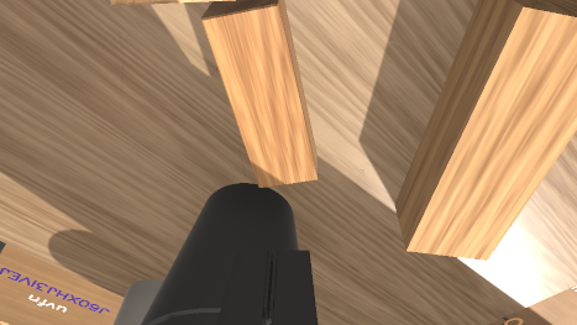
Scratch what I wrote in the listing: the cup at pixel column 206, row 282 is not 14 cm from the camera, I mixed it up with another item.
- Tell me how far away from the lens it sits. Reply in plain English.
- That's 18 cm.
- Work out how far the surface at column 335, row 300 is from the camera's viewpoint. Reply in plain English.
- Somewhere near 32 cm.
